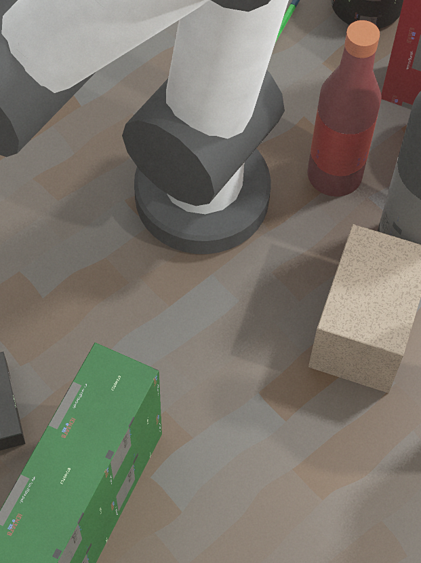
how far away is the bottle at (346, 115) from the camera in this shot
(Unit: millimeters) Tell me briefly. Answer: The bottle at (346, 115) is at a depth of 1139 millimeters.
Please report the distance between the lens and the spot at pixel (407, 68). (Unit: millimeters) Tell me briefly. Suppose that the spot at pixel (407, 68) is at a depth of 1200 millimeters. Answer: The depth of the spot at pixel (407, 68) is 1200 millimeters.
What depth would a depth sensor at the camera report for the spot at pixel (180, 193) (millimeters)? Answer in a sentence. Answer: The spot at pixel (180, 193) has a depth from the camera of 1090 millimeters.
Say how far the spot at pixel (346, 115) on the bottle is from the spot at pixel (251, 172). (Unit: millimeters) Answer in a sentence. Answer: Measured in 3D, the distance from the spot at pixel (346, 115) on the bottle to the spot at pixel (251, 172) is 131 millimeters.
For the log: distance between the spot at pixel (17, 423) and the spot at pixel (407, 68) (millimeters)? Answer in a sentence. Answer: The straight-line distance between the spot at pixel (17, 423) and the spot at pixel (407, 68) is 527 millimeters.
